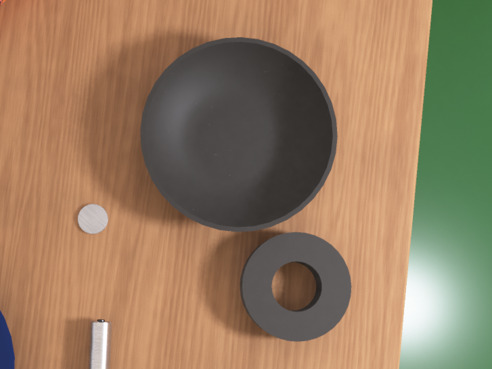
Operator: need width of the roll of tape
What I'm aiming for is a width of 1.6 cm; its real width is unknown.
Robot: Around 7.1 cm, I'd say.
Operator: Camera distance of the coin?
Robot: Around 46.5 cm.
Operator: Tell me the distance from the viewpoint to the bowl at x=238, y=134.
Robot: 46.8 cm or so.
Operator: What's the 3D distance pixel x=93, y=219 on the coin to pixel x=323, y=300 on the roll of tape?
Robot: About 16 cm, straight-line.
